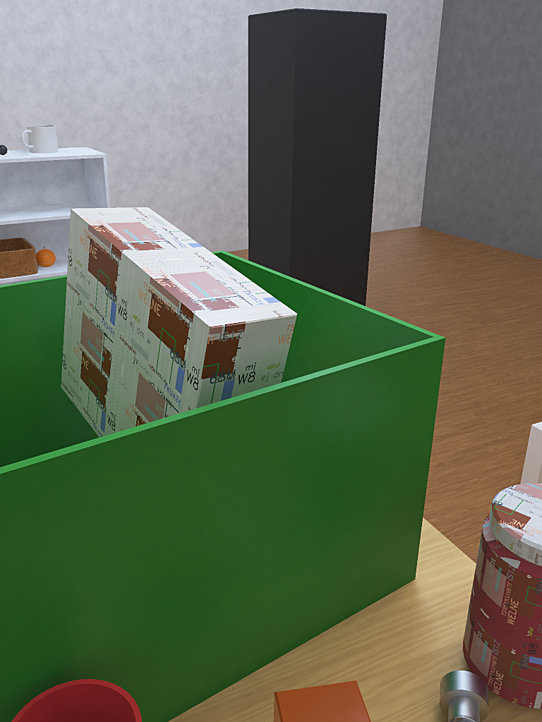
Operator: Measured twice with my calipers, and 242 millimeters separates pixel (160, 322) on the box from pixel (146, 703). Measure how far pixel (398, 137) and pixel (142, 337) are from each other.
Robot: about 4837 millimeters
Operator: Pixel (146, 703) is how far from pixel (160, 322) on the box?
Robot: 242 millimeters
